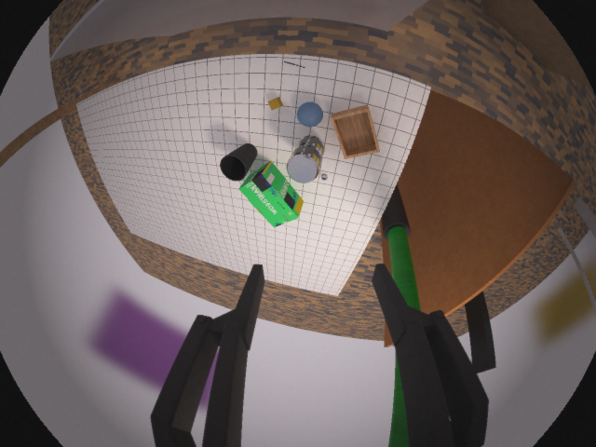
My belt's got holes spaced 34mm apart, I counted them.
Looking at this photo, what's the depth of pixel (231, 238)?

813mm

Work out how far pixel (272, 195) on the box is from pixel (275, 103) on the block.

225mm

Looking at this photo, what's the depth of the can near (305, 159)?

368mm

